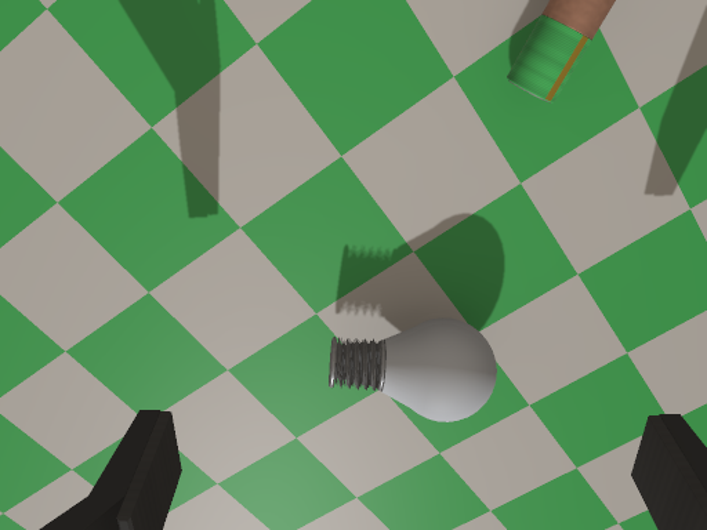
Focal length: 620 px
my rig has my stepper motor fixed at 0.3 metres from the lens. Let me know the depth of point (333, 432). 0.168 metres
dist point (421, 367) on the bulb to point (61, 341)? 0.088 metres
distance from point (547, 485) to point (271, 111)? 0.129 metres
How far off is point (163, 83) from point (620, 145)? 0.096 metres
